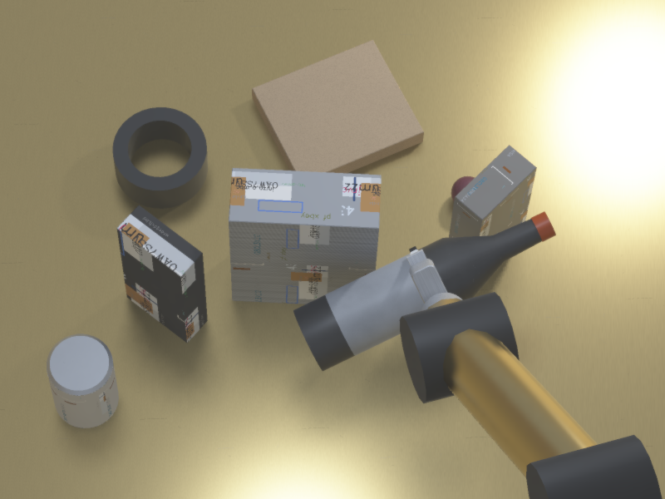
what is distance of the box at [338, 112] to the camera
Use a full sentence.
Along the camera's viewing axis, the box at [338, 112] is 2.85 m out.
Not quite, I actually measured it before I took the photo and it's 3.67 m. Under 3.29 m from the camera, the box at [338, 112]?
No.
